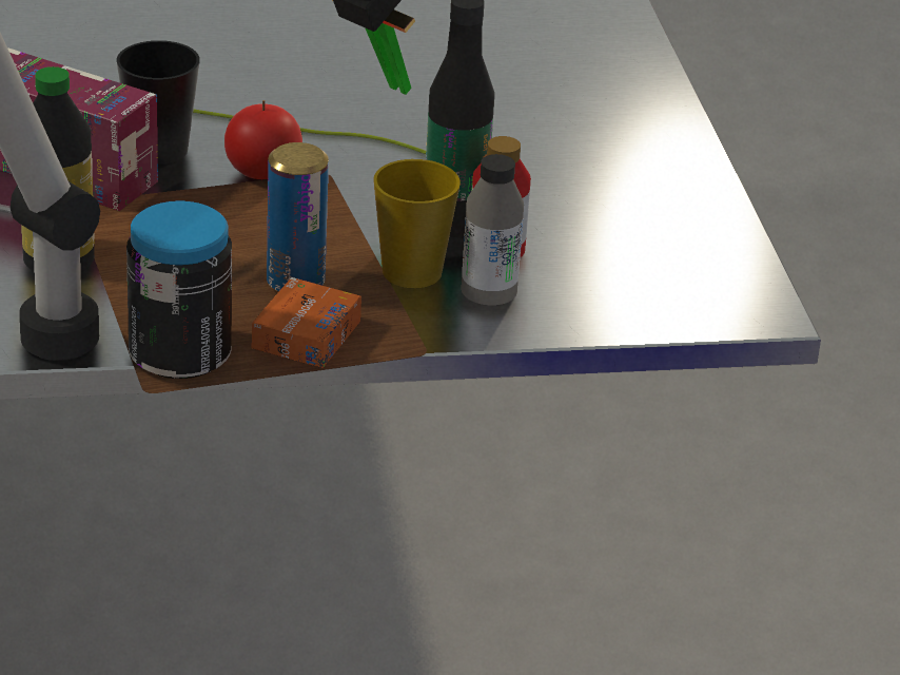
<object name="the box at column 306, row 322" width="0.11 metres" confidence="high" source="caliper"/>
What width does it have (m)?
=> 0.11 metres
